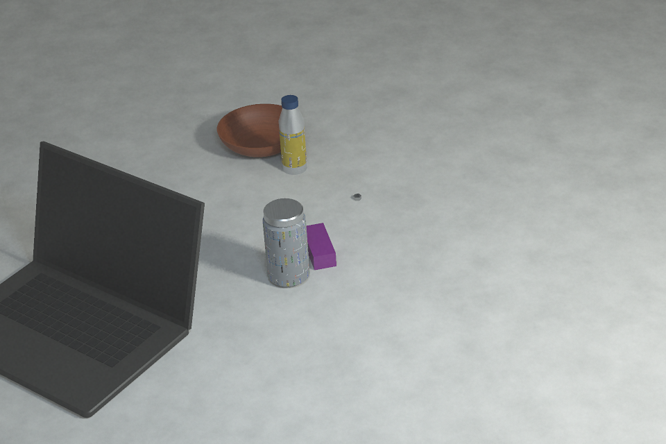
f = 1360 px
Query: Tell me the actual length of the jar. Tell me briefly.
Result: Around 15 cm, longest side.
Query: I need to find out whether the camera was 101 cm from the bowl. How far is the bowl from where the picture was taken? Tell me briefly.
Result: Roughly 259 cm.
